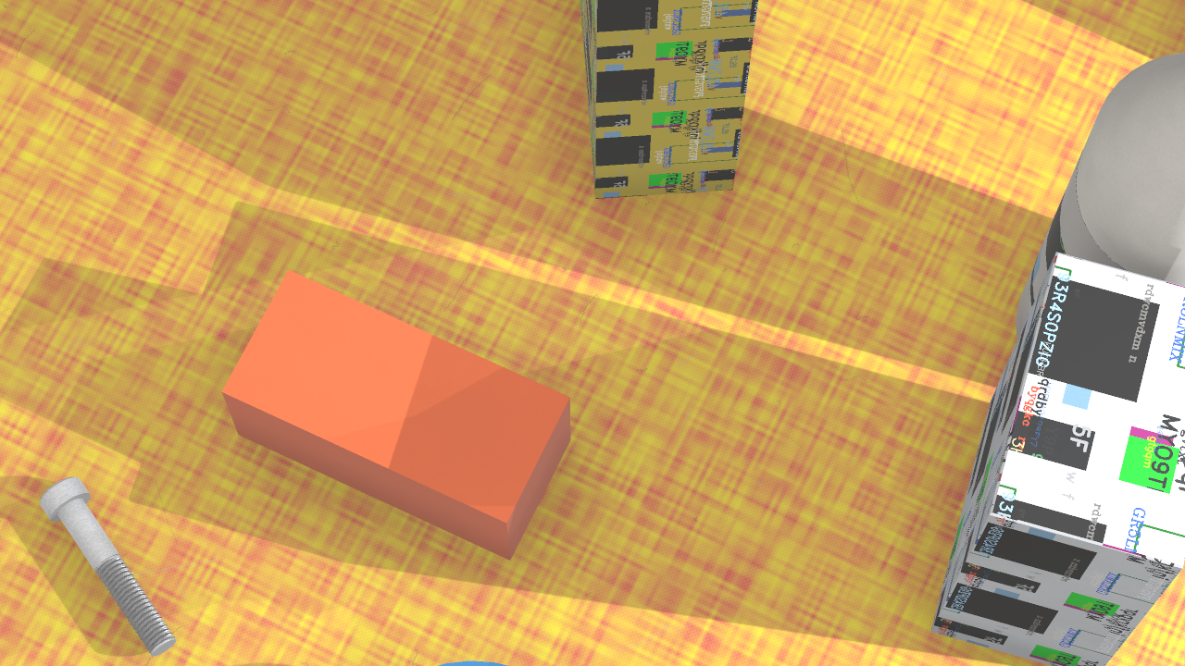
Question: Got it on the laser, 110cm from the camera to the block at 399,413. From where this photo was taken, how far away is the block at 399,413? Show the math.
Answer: Depth = 110.0 cm (your figure)
There's nothing to calculate: the depth is 110.0 cm.
